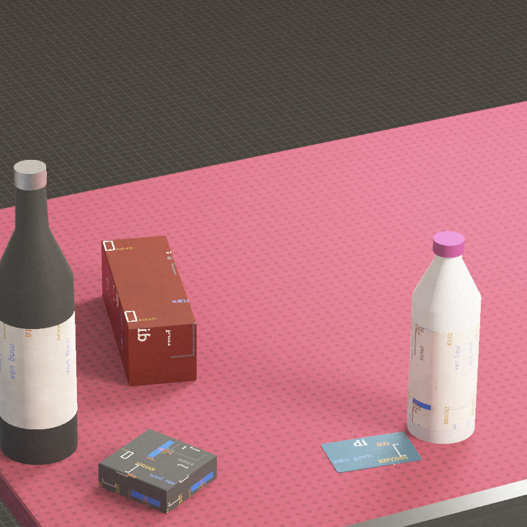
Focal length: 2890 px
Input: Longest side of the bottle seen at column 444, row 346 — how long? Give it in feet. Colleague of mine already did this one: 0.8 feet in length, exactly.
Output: 0.8
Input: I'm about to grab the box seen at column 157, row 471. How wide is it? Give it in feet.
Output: 0.3
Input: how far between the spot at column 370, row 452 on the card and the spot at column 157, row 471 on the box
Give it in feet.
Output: 0.8
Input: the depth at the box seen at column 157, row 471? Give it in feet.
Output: 10.1
